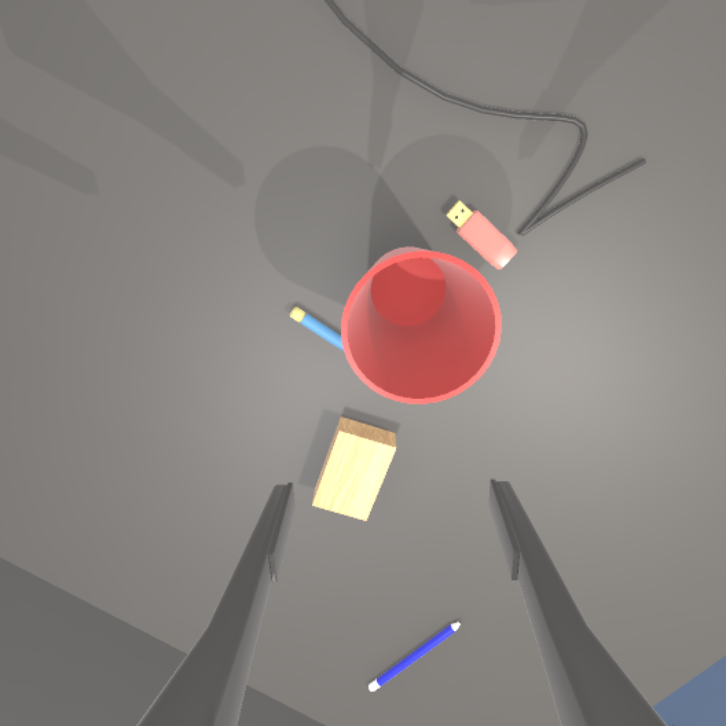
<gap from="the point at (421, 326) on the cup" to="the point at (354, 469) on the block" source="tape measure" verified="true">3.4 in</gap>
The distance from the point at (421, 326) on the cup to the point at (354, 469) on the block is 3.4 in.
